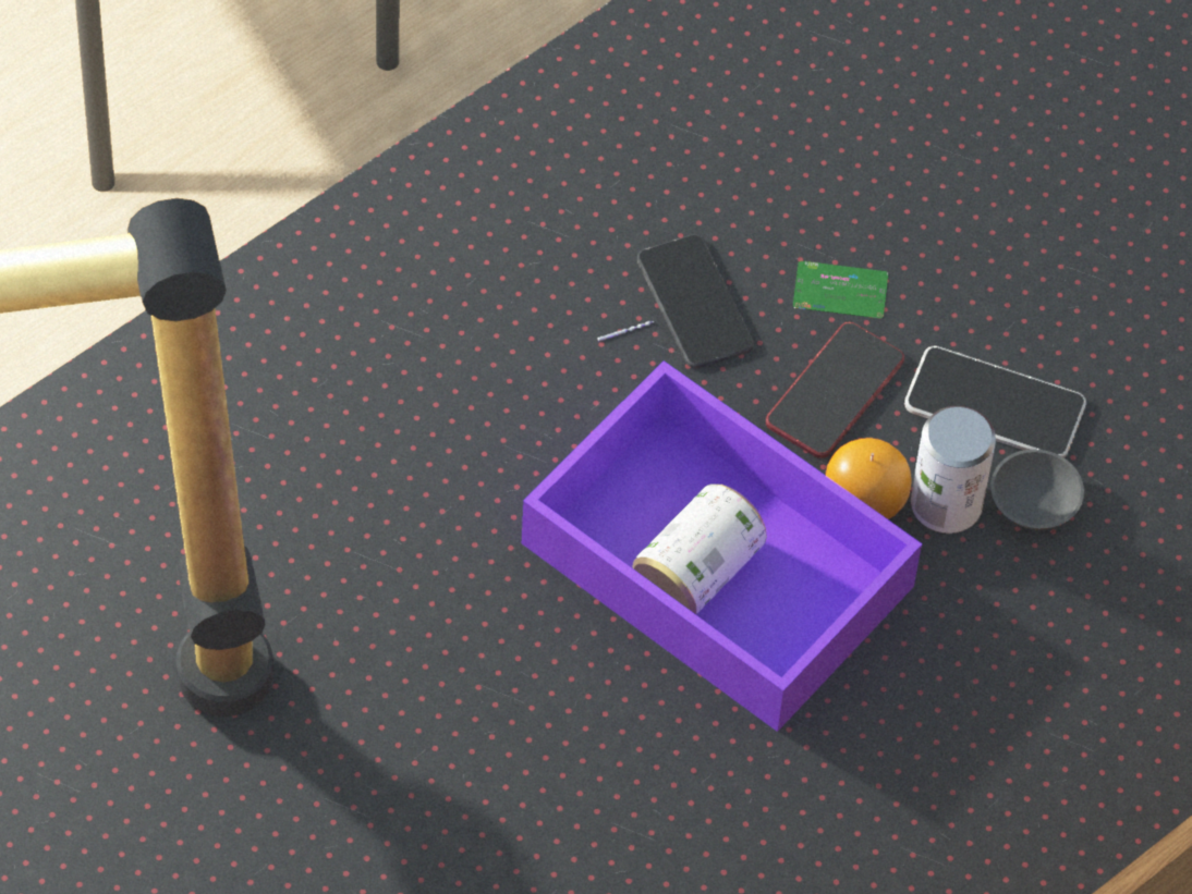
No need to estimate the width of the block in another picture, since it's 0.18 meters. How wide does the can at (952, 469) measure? Roughly 0.06 meters
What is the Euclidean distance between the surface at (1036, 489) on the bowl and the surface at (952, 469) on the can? Roughly 0.15 meters
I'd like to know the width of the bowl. Roughly 0.08 meters
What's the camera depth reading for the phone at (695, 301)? Roughly 4.49 meters
